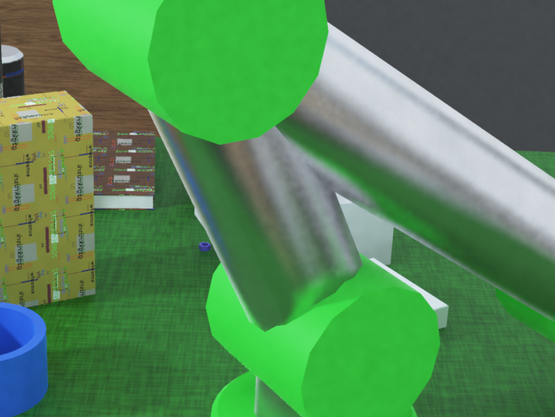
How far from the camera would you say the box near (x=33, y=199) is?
1019 millimeters.
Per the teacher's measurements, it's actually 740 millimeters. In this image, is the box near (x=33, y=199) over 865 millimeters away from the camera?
No.
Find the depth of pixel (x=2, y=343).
702 millimeters.
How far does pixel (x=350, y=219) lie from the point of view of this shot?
816 millimeters.
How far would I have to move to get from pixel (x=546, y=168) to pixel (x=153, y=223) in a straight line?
334 millimeters.
